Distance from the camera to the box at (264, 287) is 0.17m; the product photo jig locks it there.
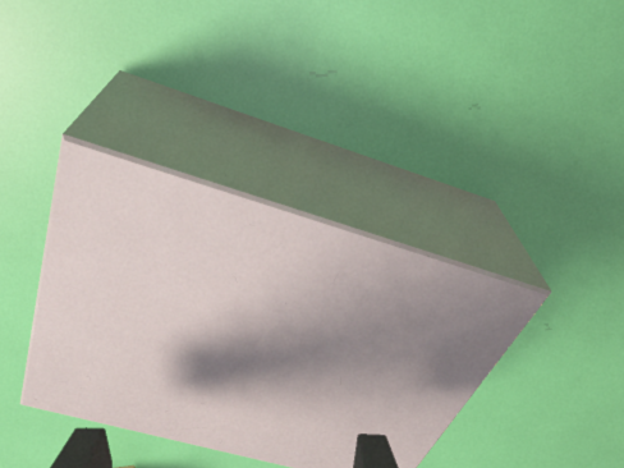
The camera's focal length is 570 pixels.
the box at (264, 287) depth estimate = 0.17m
